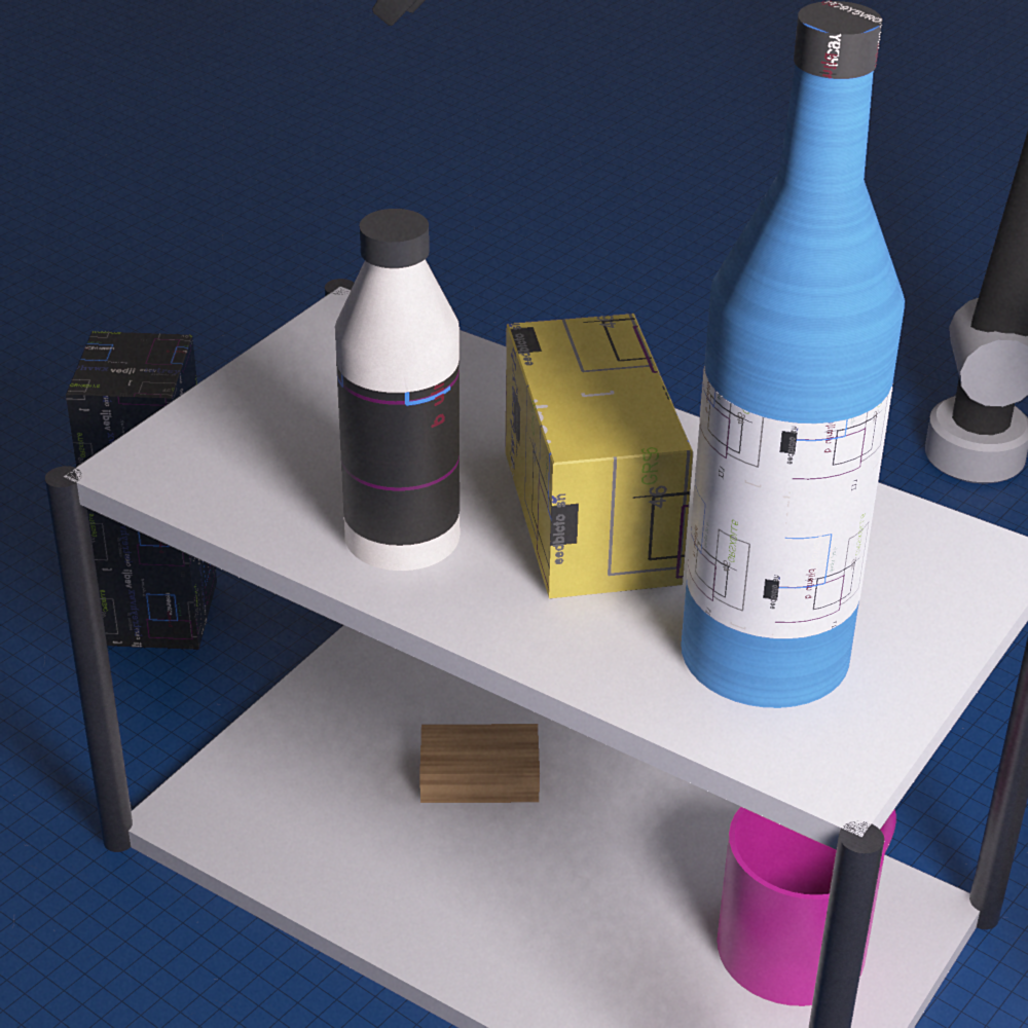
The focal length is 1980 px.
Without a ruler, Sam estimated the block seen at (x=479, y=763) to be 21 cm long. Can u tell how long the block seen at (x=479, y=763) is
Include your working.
Depth ≈ 115.2 cm
Edges: (420, 763), (539, 763)
Size in the image = 539 − 420 = 119 px
Actual size = depth × size in the image ÷ focal length = 115.2 × 119 ÷ 1980 = 6.9 cm
